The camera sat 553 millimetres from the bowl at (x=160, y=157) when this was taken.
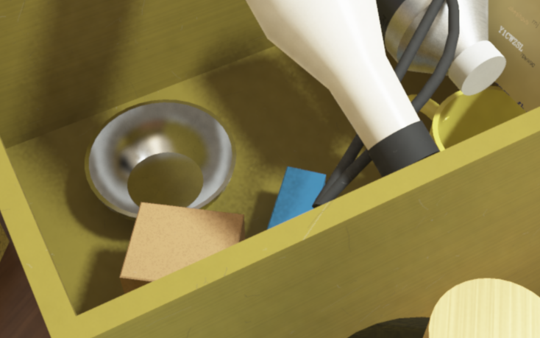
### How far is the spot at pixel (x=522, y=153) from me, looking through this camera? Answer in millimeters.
The depth is 316 millimetres.

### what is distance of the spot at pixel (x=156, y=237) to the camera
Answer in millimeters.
The camera is 446 millimetres from the spot at pixel (x=156, y=237).

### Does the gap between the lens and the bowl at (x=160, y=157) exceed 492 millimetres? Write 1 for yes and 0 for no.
1

